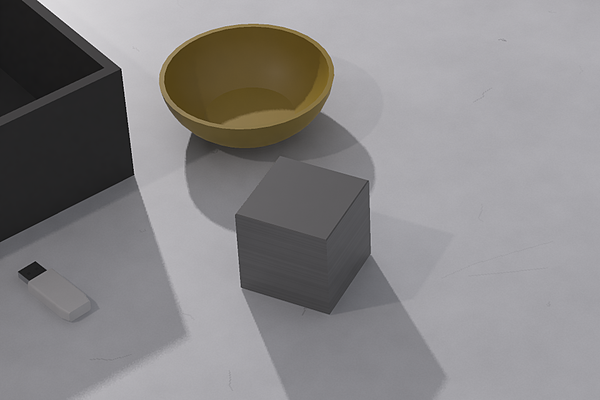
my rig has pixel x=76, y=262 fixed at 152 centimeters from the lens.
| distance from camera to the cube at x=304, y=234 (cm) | 143 |
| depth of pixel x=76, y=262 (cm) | 152 |
